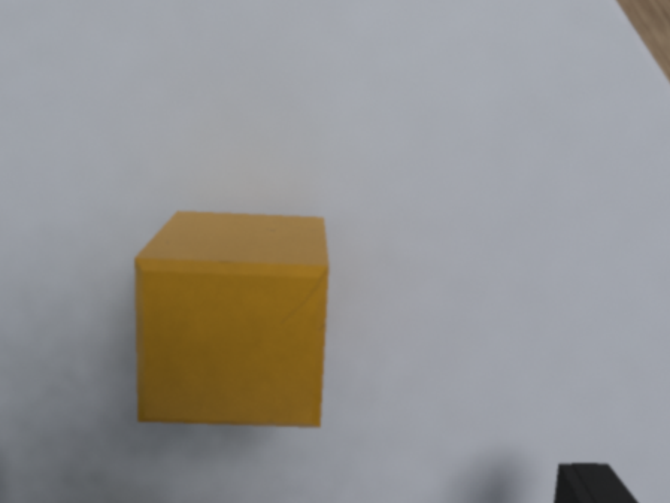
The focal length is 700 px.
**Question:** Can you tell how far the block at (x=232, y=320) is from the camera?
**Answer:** 100 millimeters.

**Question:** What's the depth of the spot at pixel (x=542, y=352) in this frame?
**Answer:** 143 millimeters.

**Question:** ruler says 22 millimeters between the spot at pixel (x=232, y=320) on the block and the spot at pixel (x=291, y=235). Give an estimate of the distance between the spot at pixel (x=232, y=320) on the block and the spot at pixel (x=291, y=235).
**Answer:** 22 millimeters.

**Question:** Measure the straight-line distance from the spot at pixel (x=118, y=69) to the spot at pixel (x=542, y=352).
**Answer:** 97 millimeters.

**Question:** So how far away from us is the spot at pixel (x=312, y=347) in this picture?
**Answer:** 100 millimeters.

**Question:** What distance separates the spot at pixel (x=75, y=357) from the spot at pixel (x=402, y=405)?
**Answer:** 66 millimeters.

